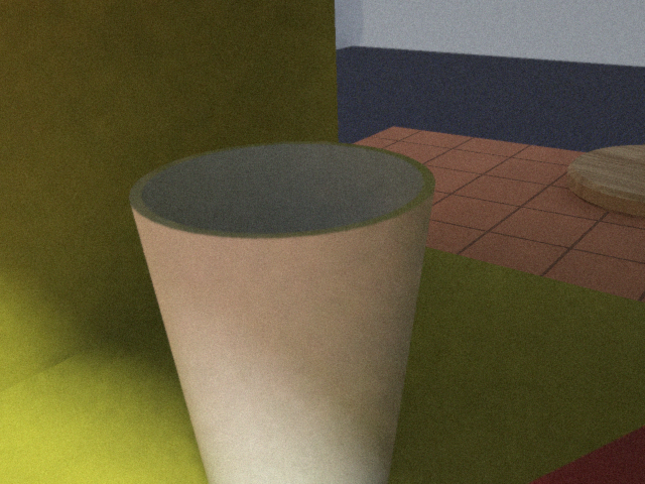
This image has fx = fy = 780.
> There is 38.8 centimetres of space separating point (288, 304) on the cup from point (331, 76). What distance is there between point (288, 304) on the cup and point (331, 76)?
Based on your figure, 38.8 centimetres.
